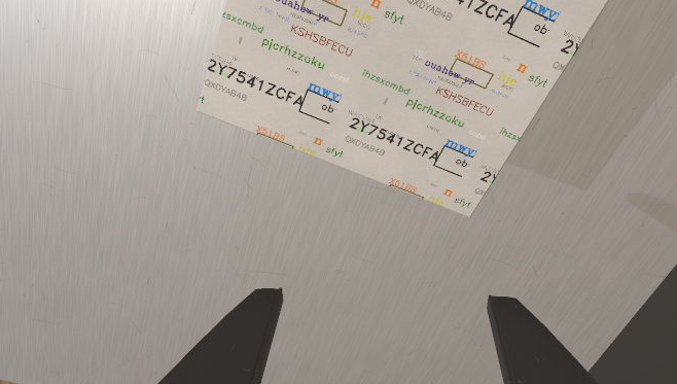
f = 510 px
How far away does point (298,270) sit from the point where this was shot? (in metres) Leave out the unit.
0.32
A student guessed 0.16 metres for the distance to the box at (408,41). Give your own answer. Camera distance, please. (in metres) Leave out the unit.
0.17
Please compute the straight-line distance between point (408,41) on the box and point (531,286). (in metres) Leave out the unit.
0.203
